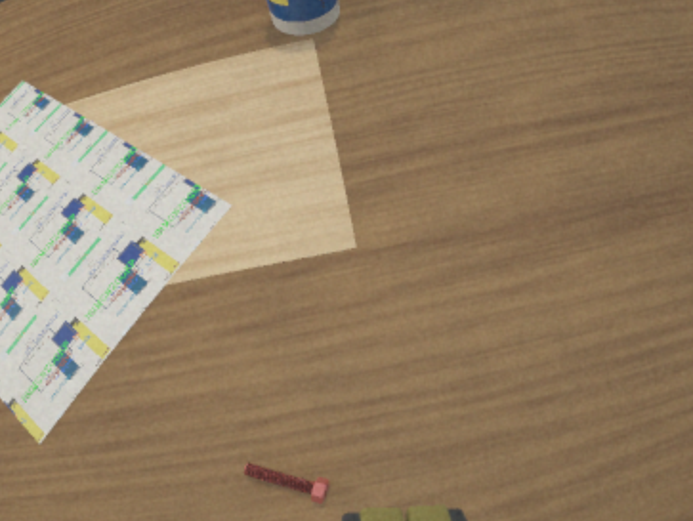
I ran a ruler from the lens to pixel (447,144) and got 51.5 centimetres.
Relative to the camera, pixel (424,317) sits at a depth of 44.4 centimetres.
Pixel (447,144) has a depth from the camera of 51.5 centimetres.
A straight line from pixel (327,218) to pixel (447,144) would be 13.3 centimetres long.
